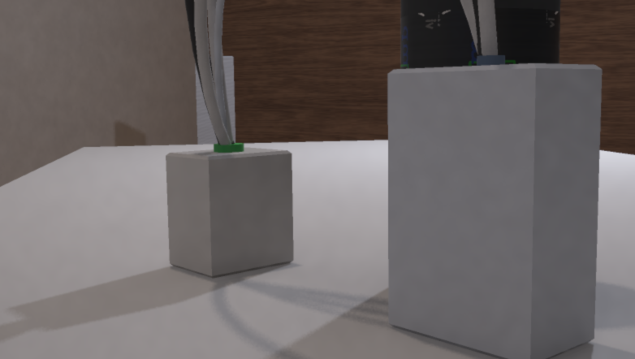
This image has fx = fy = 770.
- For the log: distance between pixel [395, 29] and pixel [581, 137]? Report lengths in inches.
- Looks like 132.3 inches.
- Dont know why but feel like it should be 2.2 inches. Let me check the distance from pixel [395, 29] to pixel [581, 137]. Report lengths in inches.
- Just about 132.3 inches.
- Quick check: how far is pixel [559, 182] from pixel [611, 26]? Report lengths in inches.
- Roughly 127.3 inches.
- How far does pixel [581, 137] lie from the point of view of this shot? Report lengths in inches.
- 12.9 inches or so.
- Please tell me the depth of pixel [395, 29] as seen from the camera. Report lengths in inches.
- Looks like 142.1 inches.
